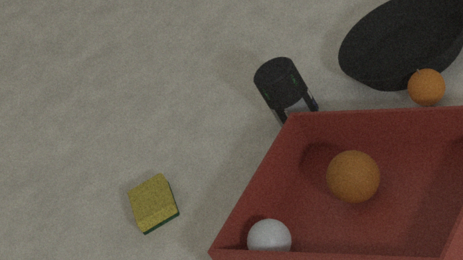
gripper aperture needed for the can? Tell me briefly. 0.07 m
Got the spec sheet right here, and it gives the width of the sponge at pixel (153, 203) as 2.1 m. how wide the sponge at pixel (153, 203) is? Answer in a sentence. Roughly 0.07 m. The 2.1 m figure must have the wrong number or unit.
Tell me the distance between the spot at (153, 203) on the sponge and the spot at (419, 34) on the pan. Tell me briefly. About 0.54 m.
